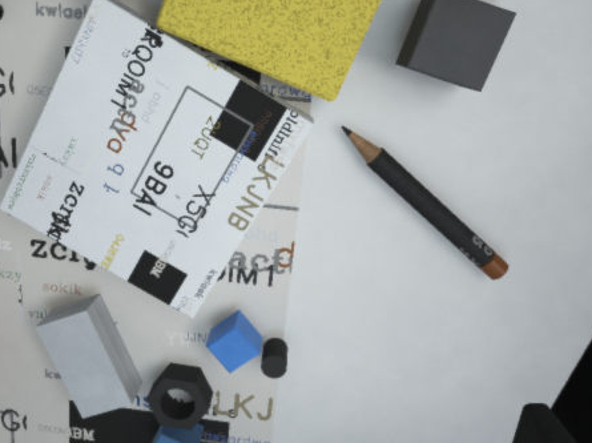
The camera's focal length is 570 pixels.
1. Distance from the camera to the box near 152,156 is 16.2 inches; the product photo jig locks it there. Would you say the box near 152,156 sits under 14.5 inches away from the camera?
No.
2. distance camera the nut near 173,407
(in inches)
19.9 inches.
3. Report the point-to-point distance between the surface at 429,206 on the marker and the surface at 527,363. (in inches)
6.7 inches.
